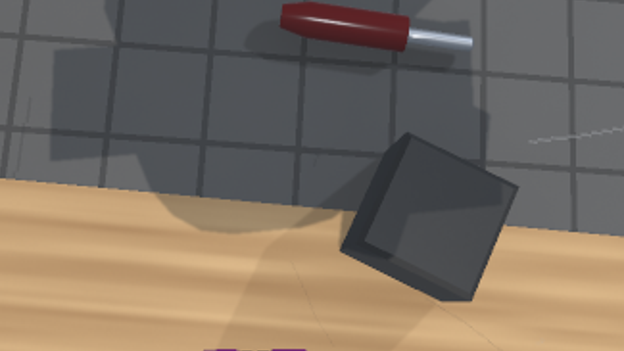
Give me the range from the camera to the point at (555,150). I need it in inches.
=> 8.5 in
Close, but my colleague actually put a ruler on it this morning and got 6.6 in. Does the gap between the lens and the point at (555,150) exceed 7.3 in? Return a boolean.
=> false
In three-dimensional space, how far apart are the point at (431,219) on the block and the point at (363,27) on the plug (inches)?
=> 1.7 in
